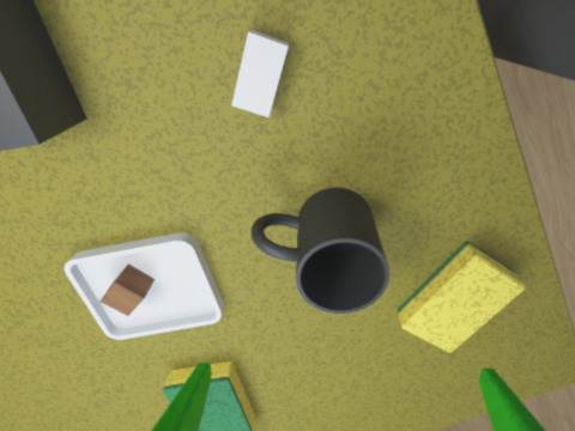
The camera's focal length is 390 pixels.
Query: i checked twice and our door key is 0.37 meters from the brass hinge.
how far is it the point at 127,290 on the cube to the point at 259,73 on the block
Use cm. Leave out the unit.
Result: 21.5
